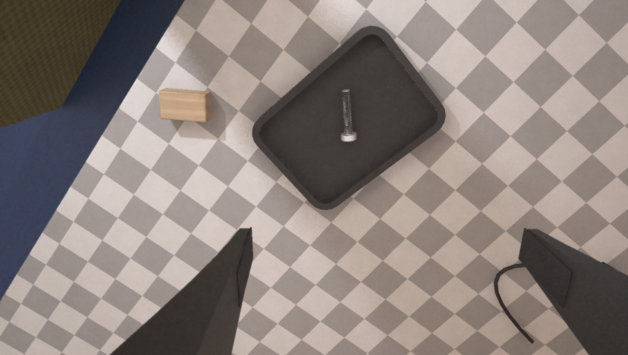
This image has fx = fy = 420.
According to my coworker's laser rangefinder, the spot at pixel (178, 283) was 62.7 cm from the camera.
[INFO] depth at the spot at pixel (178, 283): 62.7 cm
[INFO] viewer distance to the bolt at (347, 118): 50.4 cm
